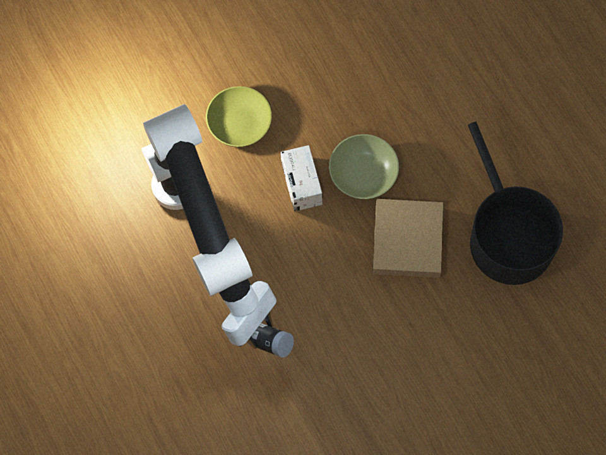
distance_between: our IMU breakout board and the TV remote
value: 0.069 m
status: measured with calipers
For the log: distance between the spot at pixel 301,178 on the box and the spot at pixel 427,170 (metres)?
0.31 m
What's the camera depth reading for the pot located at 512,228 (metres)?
It's 3.3 m away.
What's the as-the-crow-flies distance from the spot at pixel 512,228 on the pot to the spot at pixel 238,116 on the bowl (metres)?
Somewhere around 0.7 m.
